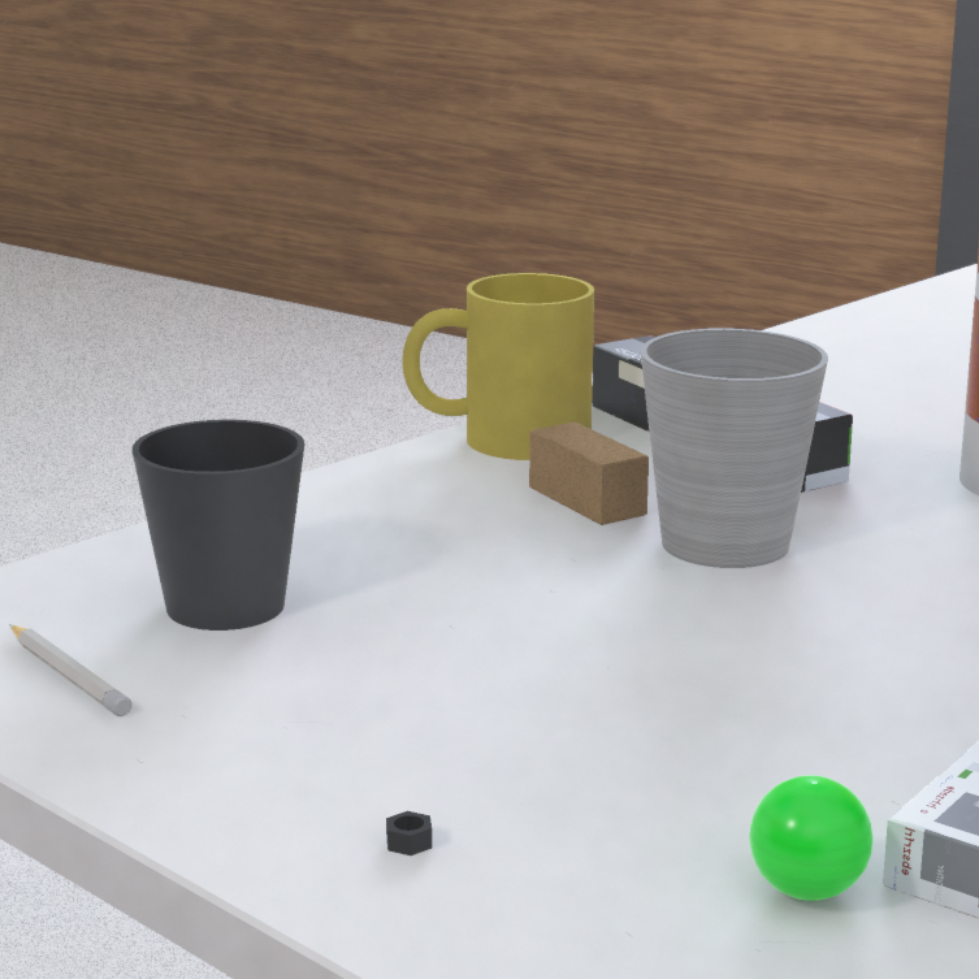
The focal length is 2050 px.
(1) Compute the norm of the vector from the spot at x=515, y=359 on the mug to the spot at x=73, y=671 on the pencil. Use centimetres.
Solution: 35.5
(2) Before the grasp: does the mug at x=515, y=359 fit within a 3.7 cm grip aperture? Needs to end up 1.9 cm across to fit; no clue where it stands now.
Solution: no
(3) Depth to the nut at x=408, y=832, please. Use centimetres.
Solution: 73.9
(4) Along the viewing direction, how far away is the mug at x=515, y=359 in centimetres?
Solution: 113.4
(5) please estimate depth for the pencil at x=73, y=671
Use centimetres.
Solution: 86.3
